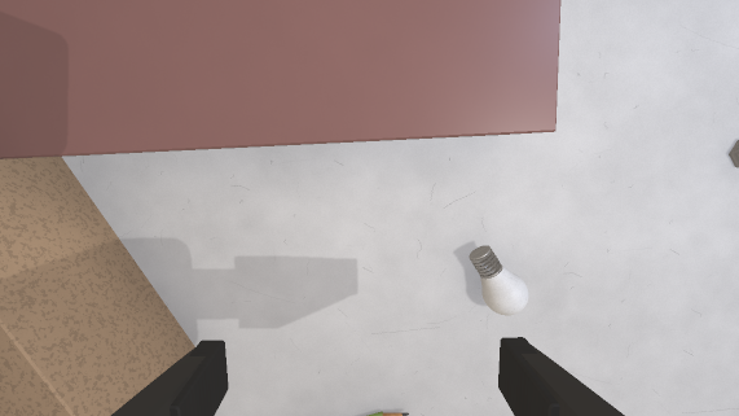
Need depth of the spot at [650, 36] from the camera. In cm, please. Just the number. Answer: 20.2
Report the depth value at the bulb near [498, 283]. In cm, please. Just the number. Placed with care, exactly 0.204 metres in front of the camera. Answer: 20.4
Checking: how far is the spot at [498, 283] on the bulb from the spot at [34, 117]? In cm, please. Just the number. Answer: 23.8
